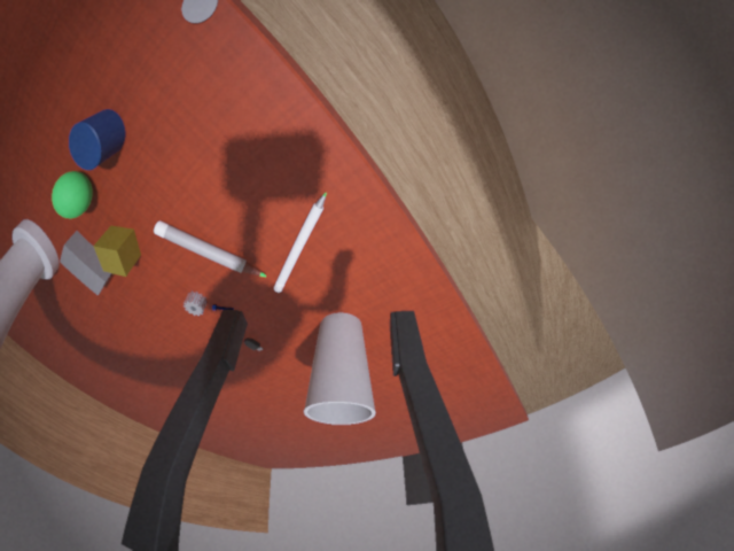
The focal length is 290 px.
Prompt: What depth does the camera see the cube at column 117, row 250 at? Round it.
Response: Approx. 19 centimetres.

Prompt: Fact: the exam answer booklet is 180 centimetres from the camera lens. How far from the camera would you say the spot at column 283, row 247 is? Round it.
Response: Approx. 24 centimetres.

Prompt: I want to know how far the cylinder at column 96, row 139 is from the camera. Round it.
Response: Approx. 12 centimetres.

